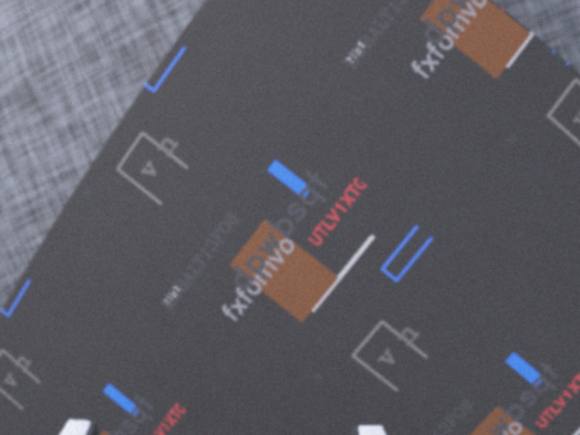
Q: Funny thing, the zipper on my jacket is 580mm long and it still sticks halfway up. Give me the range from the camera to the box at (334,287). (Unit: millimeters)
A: 166mm.
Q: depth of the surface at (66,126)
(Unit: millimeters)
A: 219mm.
